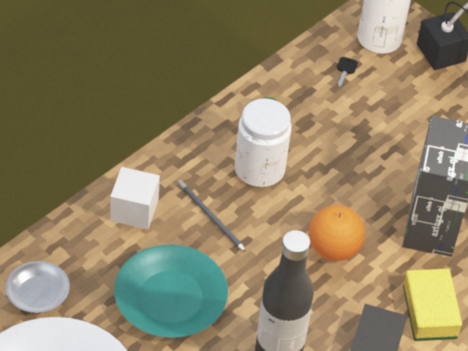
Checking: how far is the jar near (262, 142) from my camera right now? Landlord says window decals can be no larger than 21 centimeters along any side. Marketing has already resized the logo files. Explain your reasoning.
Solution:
Physical size ≈ 12.2 cm
Opposite edges: (256, 186), (268, 99)
Size in the image = √((268 − 256)² + (186 − 99)²) = 88 px
Focal length ≈ 1610 px
Distance from the camera = focal length × physical size / size in the image = 1610 × 12.2 / 88 = 223.2 cm
